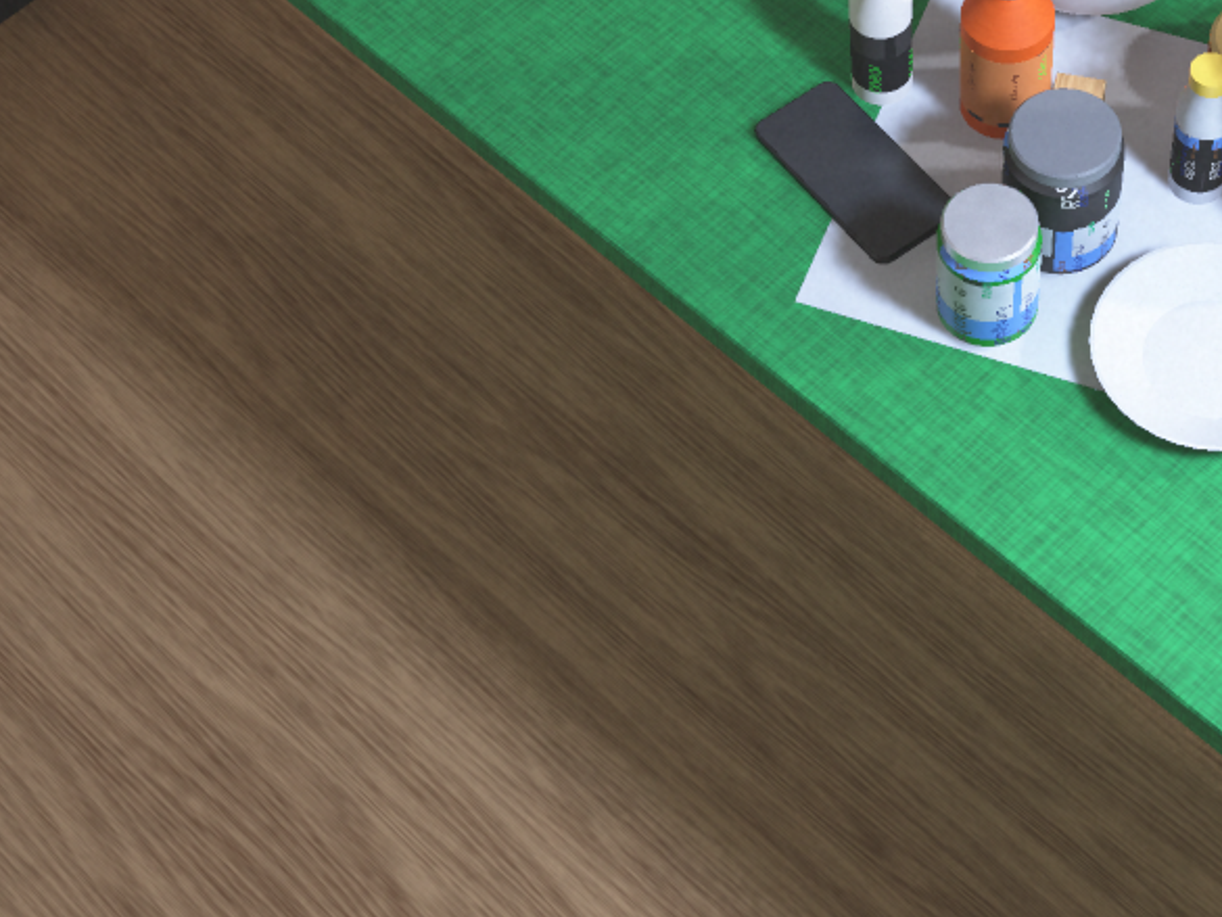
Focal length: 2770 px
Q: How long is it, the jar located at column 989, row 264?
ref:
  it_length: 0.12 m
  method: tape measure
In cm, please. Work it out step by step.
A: True size = 12.0 cm (as stated)
No estimate is needed, so the answer is 12.0 cm.
